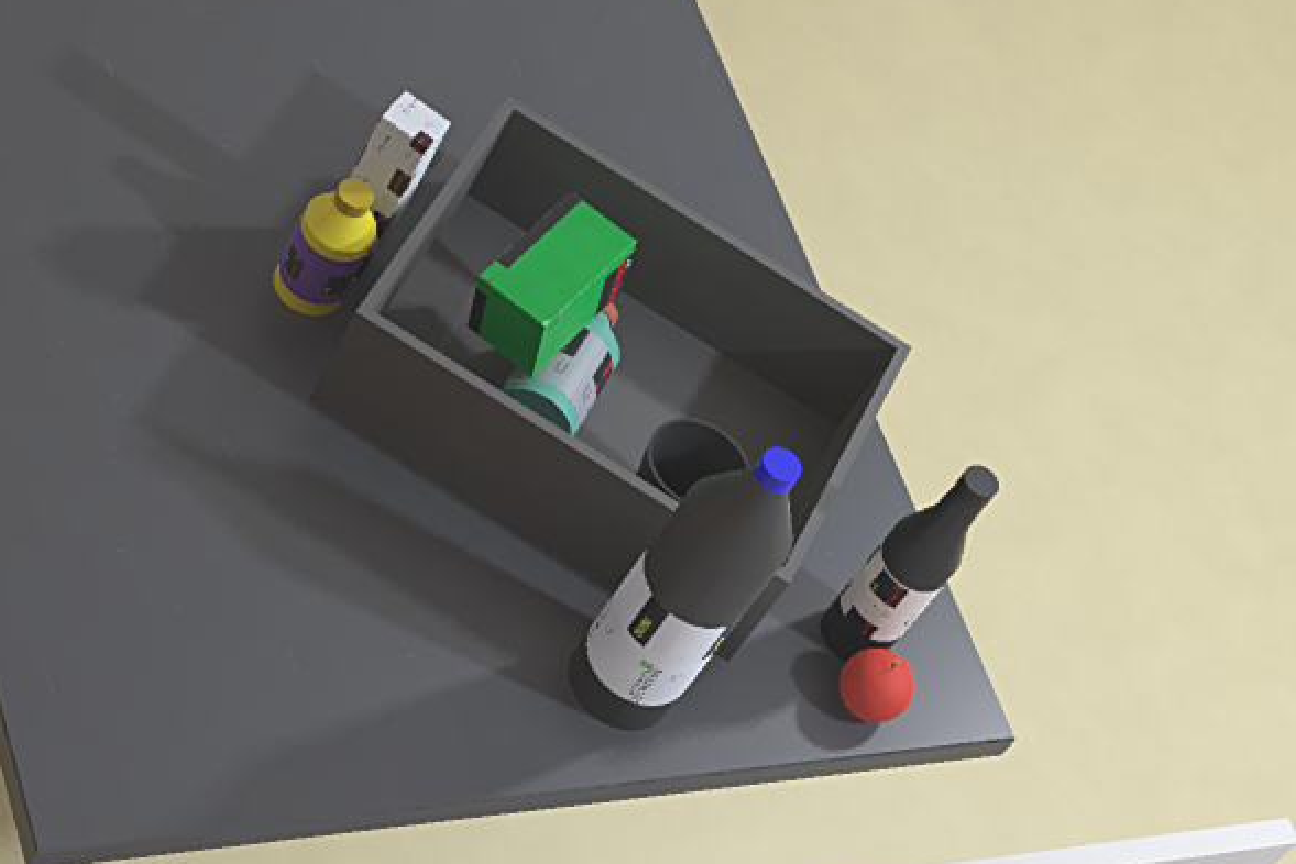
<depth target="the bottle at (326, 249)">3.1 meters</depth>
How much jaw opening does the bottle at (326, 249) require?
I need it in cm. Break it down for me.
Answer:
Distance from the camera ≈ 310.0 cm, as given
Edges: (296, 229), (361, 261)
Apparent size = √((361 - 296)² + (261 - 229)²) = 72 px
Focal length ≈ 3290 px
Real size = distance from the camera × apparent size / focal length = 310.0 × 72 / 3290 = 6.8 cm
